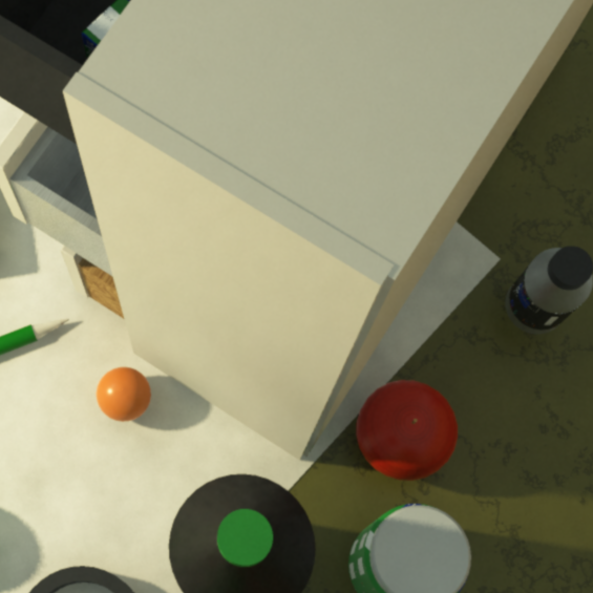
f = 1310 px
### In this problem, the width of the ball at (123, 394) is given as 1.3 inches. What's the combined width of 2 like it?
It works out to 2.6 inches.

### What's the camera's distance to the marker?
The camera is 33.8 inches from the marker.

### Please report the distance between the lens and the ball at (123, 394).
The camera is 32.5 inches from the ball at (123, 394).

